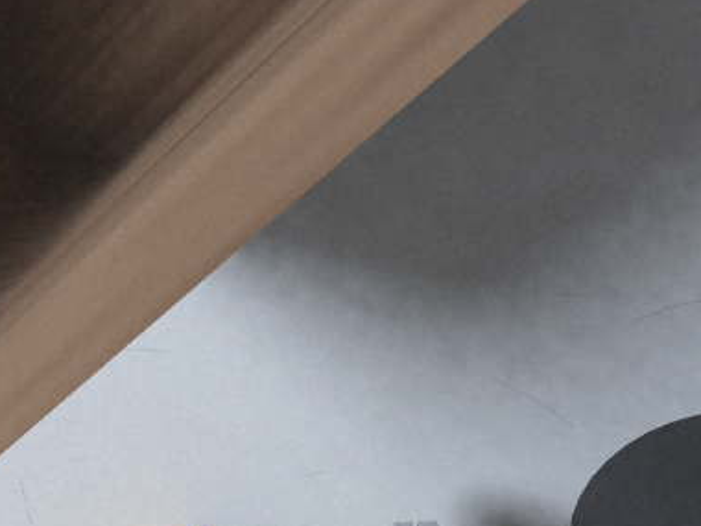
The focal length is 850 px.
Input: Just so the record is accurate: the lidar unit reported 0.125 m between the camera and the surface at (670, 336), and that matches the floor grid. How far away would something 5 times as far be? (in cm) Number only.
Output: 62.5
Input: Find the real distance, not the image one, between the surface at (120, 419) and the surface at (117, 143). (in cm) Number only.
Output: 4.5
